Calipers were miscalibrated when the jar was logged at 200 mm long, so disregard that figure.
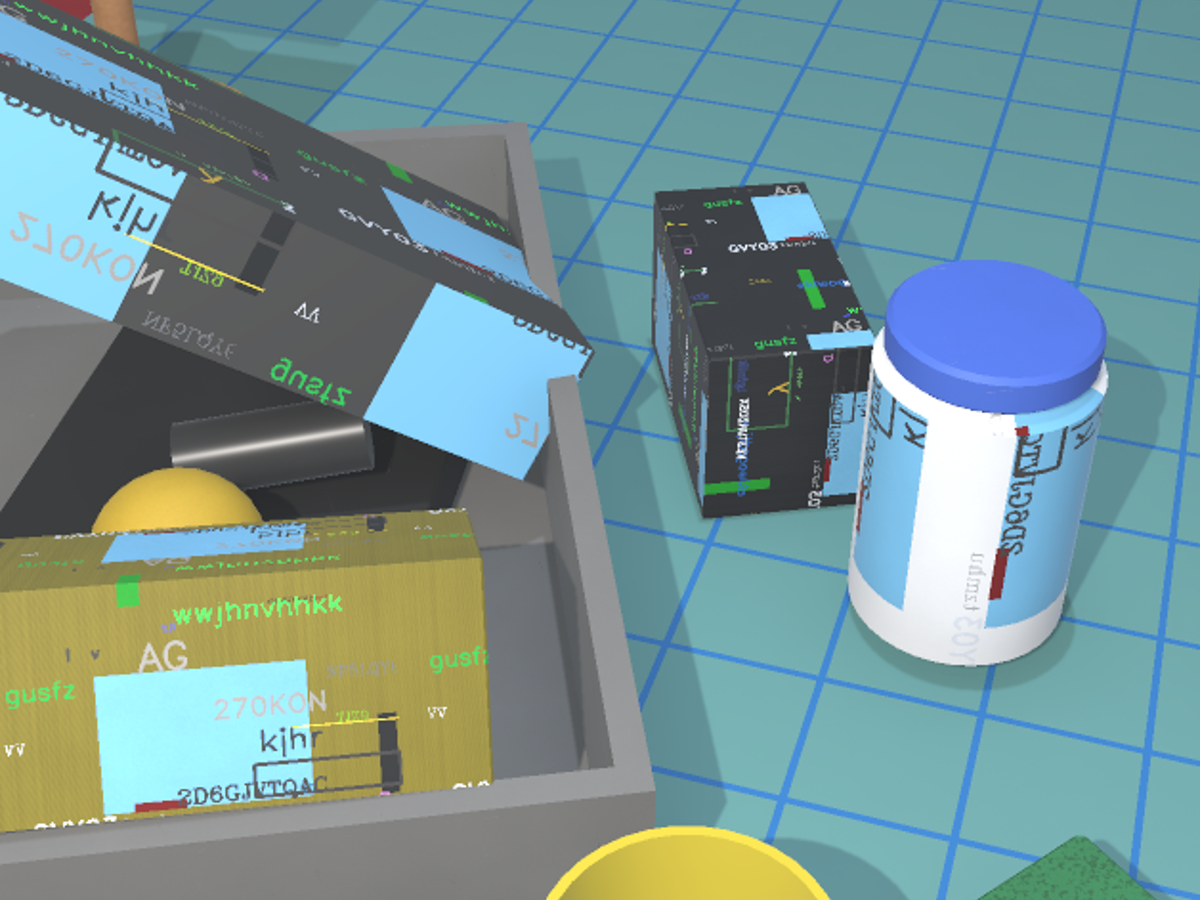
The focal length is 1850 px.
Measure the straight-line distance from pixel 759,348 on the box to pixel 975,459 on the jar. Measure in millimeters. 117 mm
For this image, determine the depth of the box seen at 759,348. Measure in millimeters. 702 mm
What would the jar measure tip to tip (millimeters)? 147 mm
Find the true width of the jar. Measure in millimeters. 79 mm
